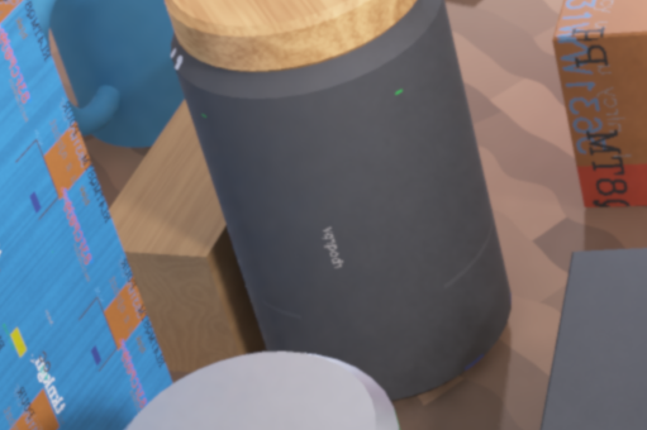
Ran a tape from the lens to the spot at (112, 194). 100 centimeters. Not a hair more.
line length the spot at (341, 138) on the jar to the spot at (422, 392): 13.1 centimeters
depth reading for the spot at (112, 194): 100 centimeters
